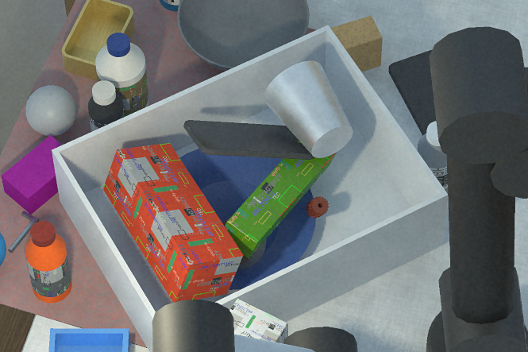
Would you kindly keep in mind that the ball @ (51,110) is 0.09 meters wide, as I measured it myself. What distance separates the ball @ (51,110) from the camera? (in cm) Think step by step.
Real size = 9.0 cm (from the question)
Opposite edges: (25, 110), (76, 110)
Size in the image = 76 - 25 = 51 px
Focal length: about 2230 px
Distance from the camera = focal length * real size / size in the image = 2230 * 9.0 / 51 = 393.5 cm
